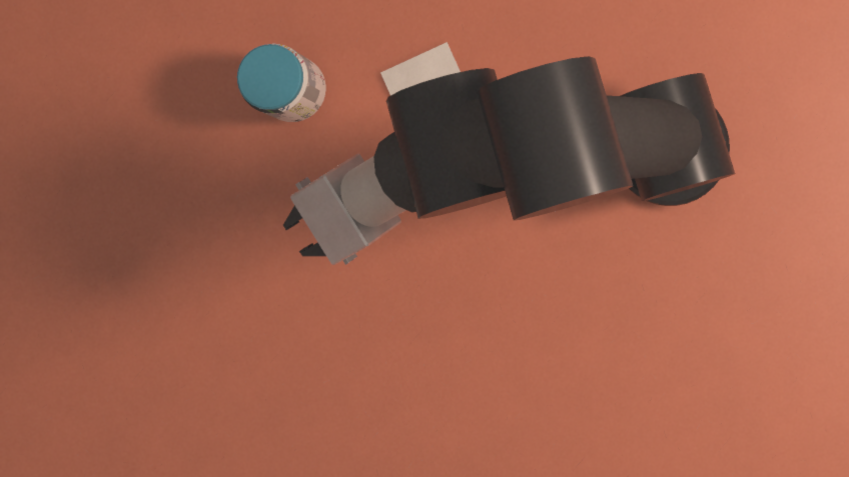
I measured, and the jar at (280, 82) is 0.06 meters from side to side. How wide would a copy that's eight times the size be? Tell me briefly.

It works out to 0.48 meters.

